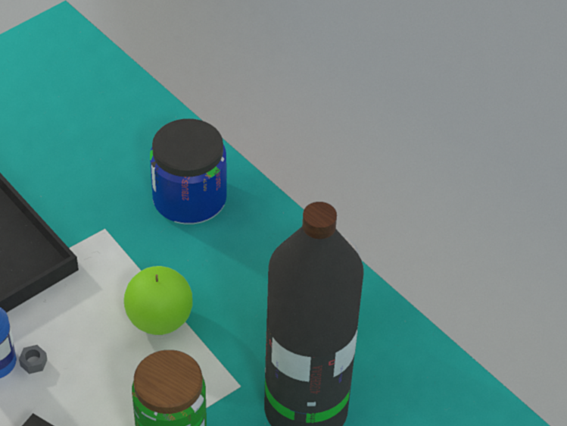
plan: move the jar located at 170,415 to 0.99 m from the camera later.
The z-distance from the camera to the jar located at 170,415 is 1.31 m.
